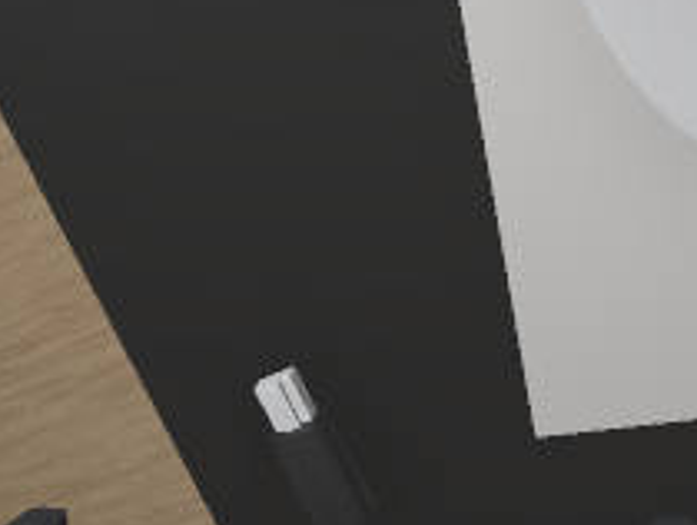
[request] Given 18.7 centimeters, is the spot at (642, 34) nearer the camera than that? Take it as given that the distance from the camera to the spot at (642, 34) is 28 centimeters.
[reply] Nope
